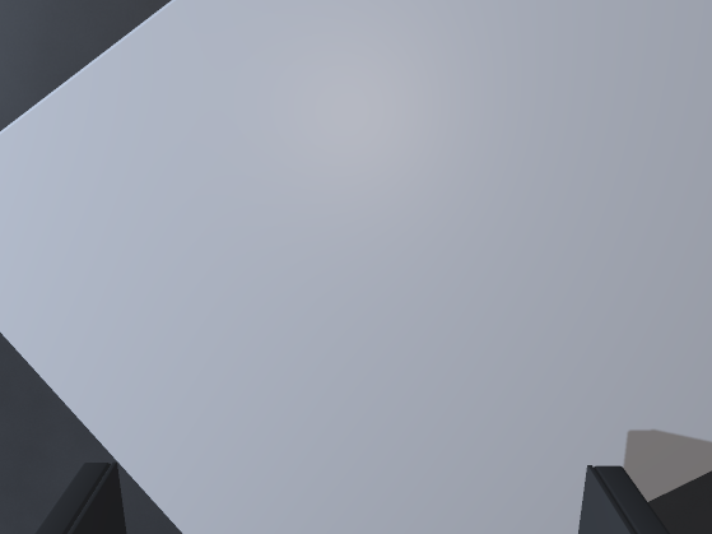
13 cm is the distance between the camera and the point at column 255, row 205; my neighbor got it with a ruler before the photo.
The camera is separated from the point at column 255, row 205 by 13 cm.
